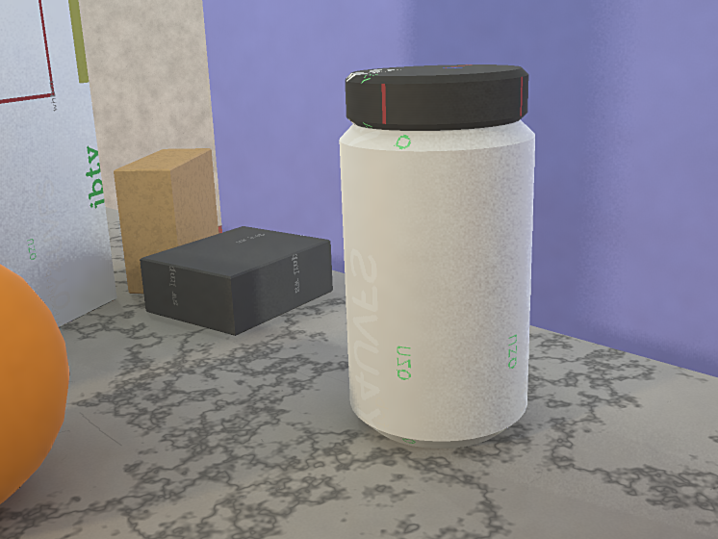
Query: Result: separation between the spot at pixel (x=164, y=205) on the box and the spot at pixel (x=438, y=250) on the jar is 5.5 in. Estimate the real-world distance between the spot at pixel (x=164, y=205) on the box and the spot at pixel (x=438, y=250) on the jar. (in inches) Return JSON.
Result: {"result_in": 5.5}
